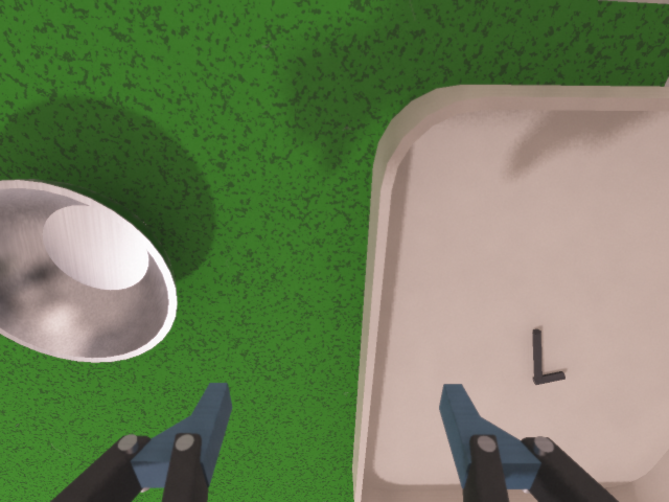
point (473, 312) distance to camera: 0.205 m
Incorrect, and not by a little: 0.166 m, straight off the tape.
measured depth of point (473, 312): 0.166 m
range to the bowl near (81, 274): 0.15 m
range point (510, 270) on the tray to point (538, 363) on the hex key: 0.058 m
